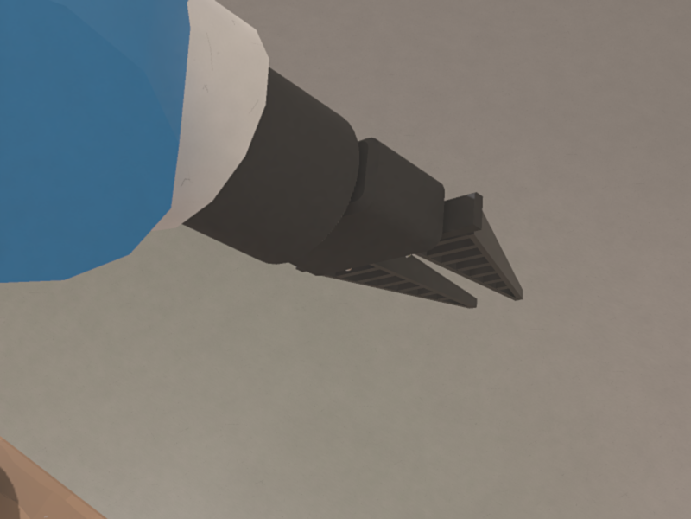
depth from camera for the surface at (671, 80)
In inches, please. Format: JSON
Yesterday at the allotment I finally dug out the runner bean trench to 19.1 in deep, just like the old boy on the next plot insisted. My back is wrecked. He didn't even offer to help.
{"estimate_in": 98.9}
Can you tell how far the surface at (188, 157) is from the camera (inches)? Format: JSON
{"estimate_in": 11}
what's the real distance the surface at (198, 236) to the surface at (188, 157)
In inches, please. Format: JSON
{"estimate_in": 71.3}
